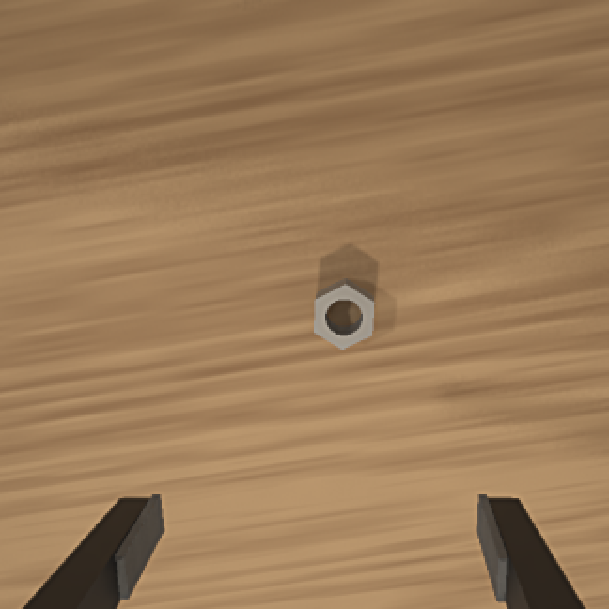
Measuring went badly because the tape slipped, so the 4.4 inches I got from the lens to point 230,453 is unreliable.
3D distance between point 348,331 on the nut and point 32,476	5.1 inches
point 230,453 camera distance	9.1 inches
